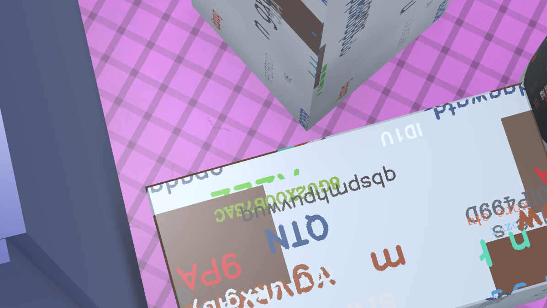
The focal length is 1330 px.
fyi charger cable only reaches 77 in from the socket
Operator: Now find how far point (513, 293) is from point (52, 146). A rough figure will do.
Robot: 8 in
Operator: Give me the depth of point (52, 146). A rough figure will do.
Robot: 11 in
